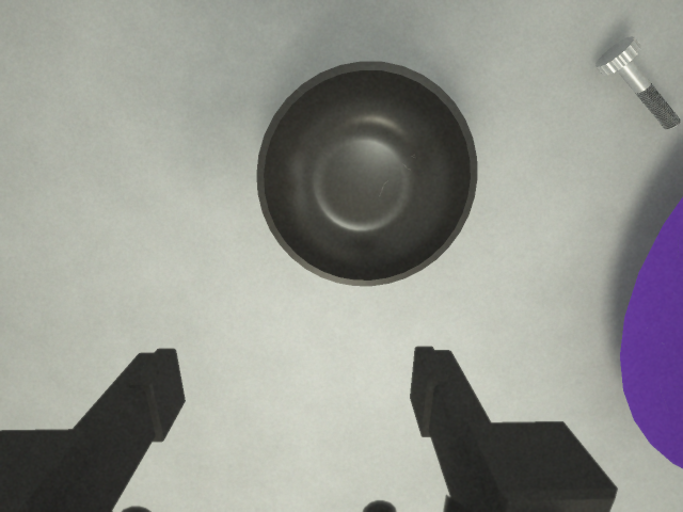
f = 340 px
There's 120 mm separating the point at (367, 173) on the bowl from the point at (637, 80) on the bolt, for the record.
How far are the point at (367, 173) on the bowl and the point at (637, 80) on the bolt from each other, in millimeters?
120
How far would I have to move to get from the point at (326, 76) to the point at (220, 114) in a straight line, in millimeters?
56
